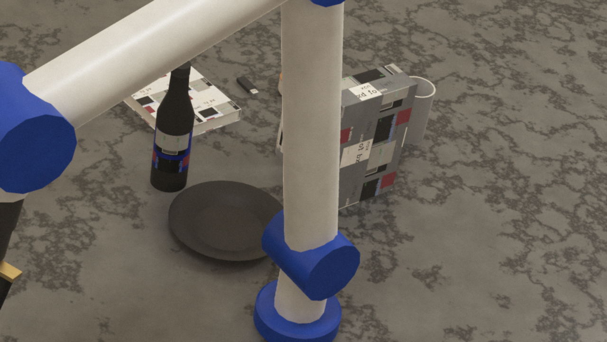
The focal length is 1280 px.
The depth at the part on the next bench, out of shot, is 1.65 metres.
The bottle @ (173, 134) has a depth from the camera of 2.01 metres.
